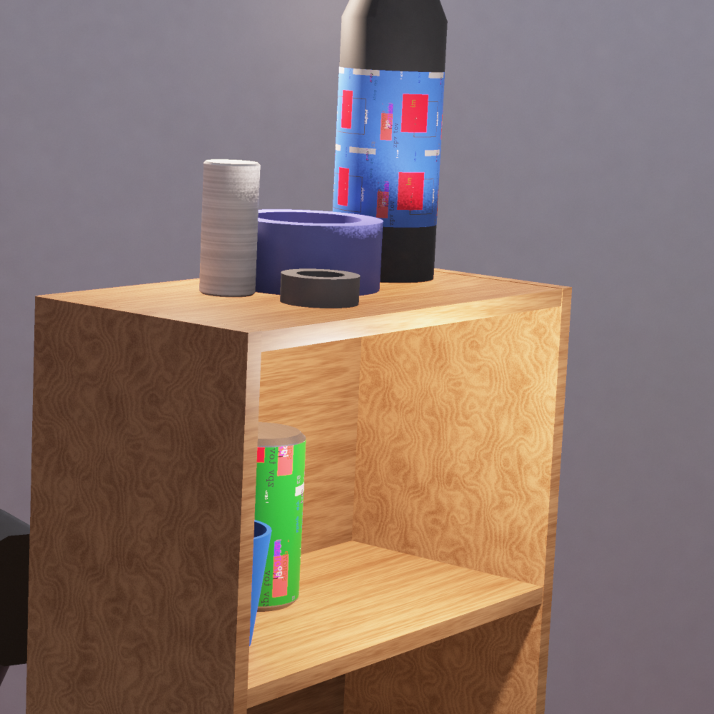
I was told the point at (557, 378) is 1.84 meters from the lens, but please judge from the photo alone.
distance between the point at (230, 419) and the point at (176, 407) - 0.04 meters
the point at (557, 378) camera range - 1.51 meters
